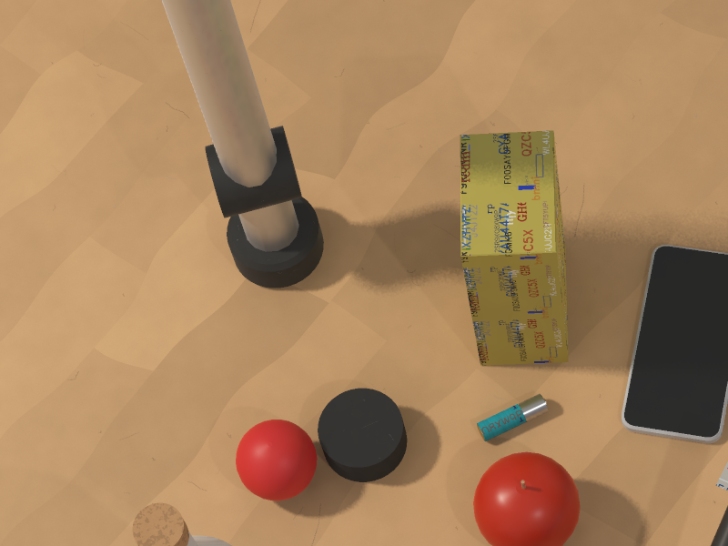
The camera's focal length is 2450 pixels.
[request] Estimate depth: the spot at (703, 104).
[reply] It's roughly 183 cm from the lens.
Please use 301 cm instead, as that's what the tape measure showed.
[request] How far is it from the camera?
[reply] You said it's 301 cm.
